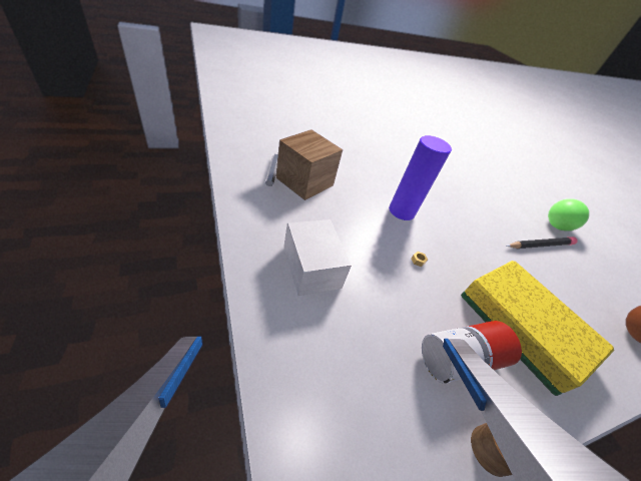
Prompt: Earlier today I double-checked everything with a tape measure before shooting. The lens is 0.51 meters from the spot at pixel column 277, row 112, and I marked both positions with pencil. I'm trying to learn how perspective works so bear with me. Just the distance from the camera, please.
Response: 0.51 meters.

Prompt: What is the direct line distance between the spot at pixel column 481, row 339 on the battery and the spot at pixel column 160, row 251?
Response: Approx. 1.21 meters.

